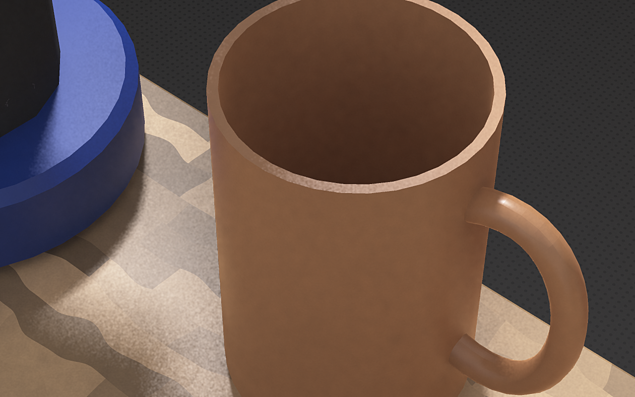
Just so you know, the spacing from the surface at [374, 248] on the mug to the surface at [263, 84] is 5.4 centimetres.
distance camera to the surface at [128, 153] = 39.8 centimetres
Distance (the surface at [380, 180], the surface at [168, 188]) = 6.5 centimetres
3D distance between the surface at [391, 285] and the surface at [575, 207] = 105.4 centimetres
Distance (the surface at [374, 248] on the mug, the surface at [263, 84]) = 5.4 centimetres
